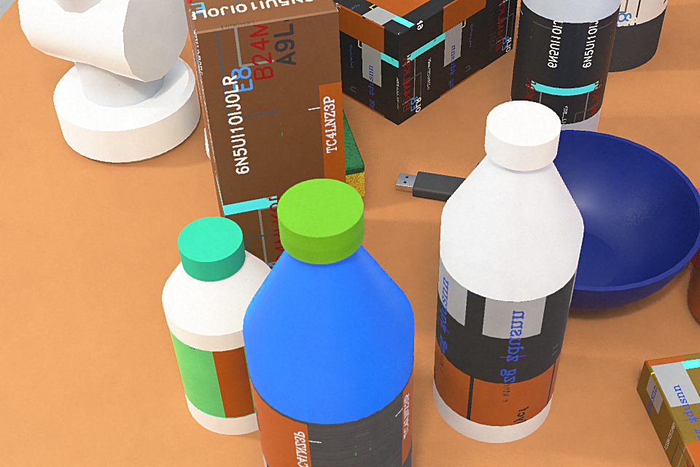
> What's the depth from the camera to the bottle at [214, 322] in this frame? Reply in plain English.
Seen from the camera, the bottle at [214, 322] lies at a depth of 452 millimetres.
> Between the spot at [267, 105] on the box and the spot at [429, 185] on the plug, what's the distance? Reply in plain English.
Between the spot at [267, 105] on the box and the spot at [429, 185] on the plug, the distance is 190 millimetres.
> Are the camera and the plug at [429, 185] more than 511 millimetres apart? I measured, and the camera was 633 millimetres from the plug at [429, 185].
yes
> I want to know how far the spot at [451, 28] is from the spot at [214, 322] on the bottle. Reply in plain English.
The straight-line distance between the spot at [214, 322] on the bottle and the spot at [451, 28] is 324 millimetres.
